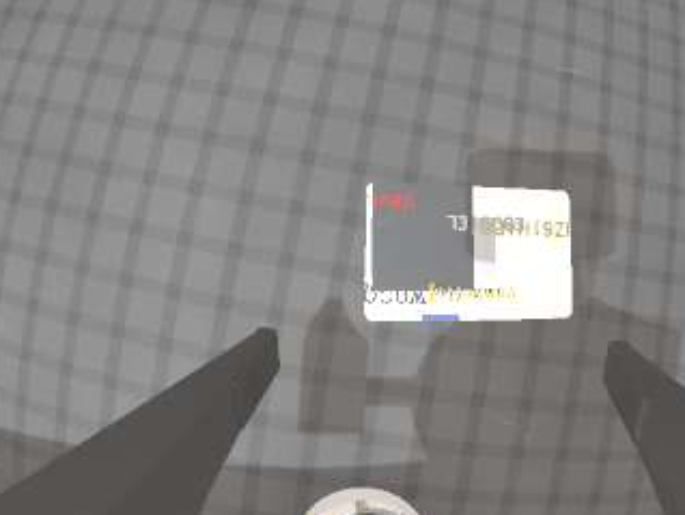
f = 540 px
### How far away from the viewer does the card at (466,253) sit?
20.8cm

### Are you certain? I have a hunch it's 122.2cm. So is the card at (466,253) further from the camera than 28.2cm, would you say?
No

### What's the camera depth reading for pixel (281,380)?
20.3cm

